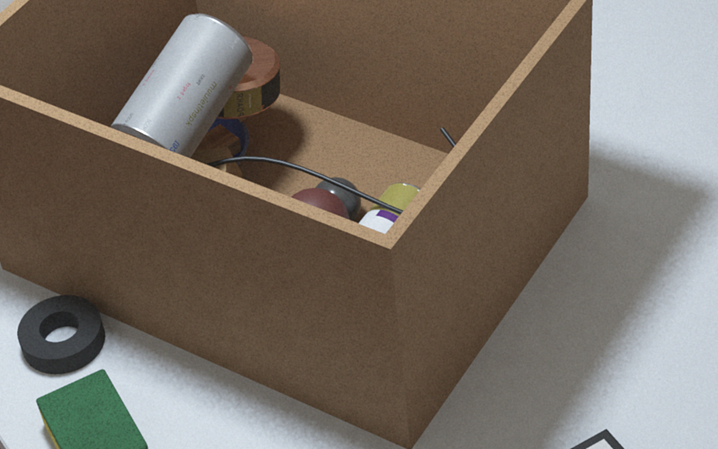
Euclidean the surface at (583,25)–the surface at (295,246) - 12 in
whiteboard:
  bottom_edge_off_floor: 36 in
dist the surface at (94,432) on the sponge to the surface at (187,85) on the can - 11 in
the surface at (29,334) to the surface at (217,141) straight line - 9 in
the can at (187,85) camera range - 51 in
